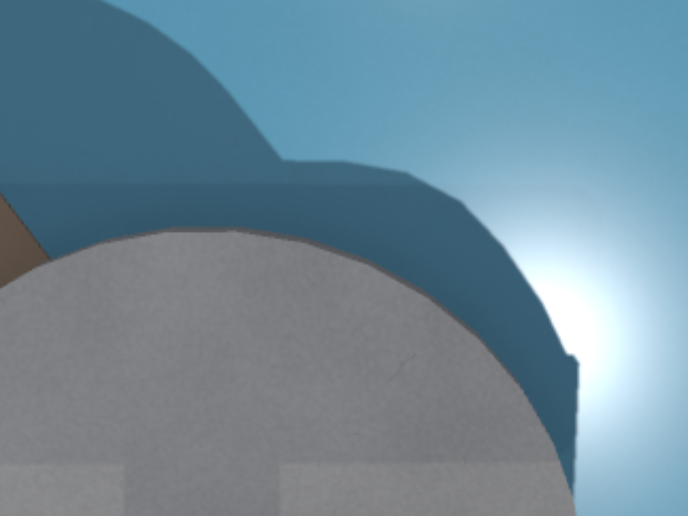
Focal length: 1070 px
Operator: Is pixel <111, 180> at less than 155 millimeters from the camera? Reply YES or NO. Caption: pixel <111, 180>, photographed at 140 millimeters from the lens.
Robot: YES.
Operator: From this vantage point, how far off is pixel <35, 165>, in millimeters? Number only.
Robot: 140
